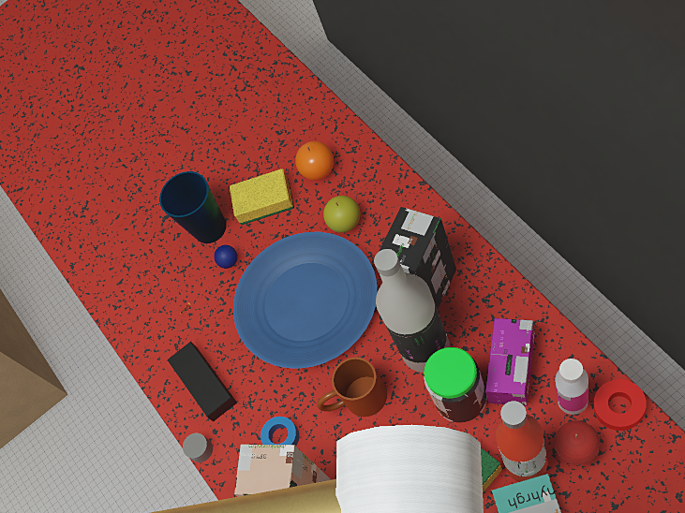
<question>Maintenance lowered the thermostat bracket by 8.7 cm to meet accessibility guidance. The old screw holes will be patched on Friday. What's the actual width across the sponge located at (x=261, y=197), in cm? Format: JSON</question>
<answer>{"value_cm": 7.2}</answer>
